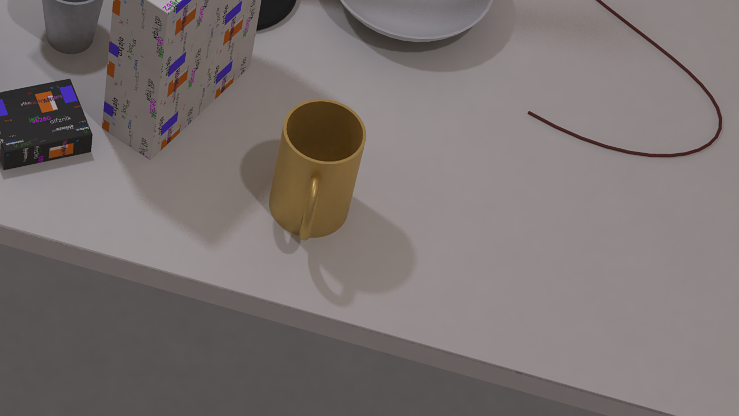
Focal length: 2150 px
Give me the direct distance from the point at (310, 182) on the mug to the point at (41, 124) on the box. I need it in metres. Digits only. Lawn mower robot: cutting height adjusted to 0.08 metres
0.28
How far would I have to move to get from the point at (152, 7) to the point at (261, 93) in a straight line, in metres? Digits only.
0.26
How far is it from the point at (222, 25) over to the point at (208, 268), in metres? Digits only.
0.23
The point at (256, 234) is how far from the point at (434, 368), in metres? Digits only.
0.93
